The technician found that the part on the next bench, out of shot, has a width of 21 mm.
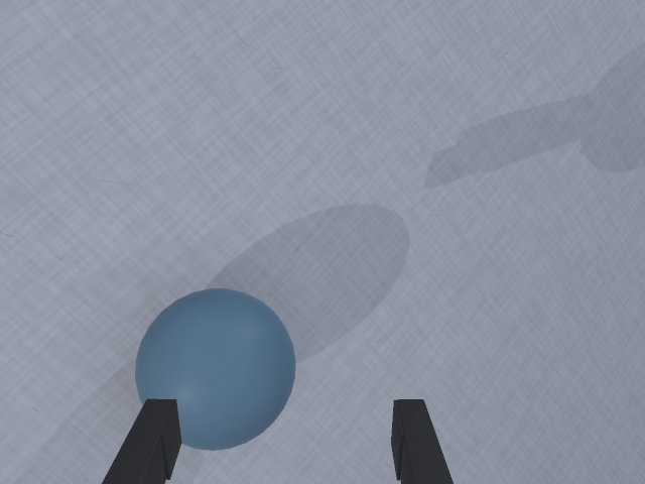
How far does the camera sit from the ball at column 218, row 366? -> approx. 210 mm
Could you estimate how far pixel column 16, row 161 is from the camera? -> approx. 240 mm
